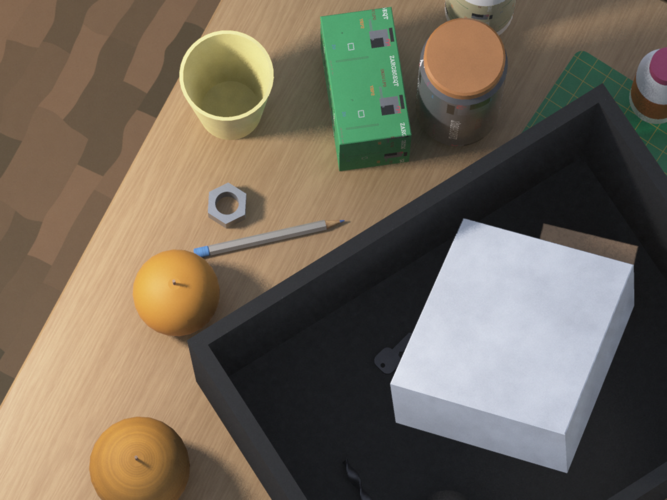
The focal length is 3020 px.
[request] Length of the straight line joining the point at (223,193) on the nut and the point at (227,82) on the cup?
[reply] 0.3 ft
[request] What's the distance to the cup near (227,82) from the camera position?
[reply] 8.7 ft
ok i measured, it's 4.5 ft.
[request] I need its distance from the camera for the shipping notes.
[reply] 4.5 ft
